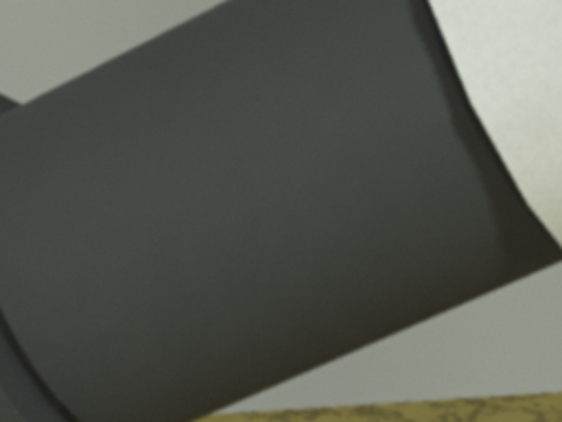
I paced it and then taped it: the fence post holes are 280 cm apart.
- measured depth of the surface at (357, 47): 31.7 cm.
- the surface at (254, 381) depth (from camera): 34.1 cm.
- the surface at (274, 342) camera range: 33.3 cm.
